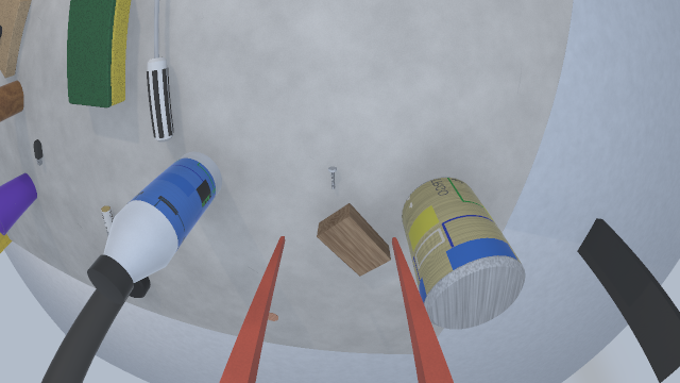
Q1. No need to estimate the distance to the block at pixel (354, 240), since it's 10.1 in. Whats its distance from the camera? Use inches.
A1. 10.1 in

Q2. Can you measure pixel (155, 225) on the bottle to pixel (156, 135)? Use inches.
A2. 4 in

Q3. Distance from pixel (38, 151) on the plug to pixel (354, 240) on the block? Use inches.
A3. 19 in

